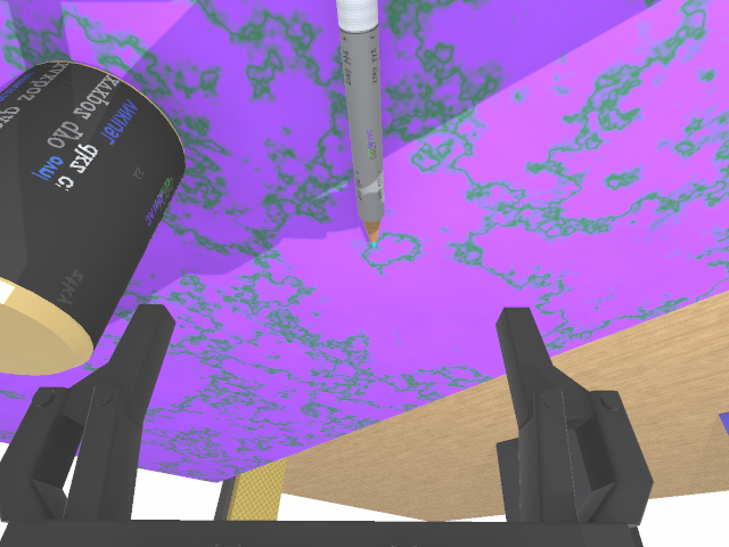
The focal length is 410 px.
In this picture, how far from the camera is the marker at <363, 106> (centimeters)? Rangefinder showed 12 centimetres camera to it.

12

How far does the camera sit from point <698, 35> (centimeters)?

11

